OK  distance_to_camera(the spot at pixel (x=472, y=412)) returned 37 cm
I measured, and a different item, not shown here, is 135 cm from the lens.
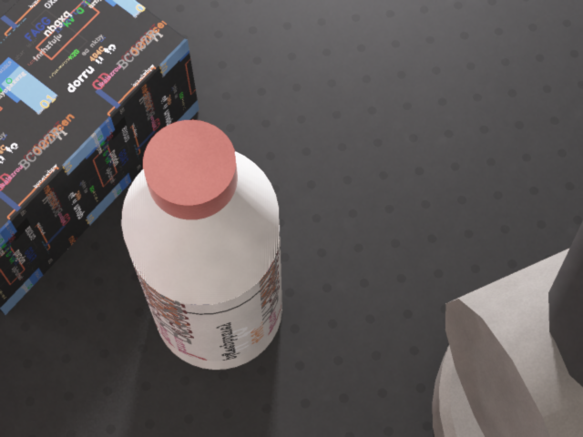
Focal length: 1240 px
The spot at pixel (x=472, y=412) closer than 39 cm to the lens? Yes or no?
Yes
